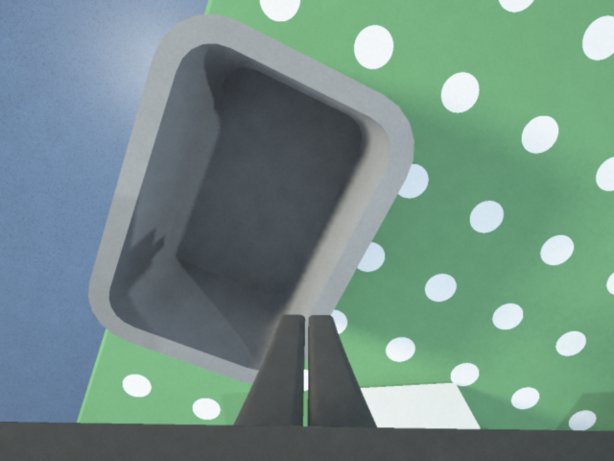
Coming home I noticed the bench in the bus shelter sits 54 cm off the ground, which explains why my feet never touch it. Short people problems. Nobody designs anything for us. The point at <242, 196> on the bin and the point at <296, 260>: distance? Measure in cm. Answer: 3.6 cm
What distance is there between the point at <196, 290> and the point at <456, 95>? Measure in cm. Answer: 12.5 cm
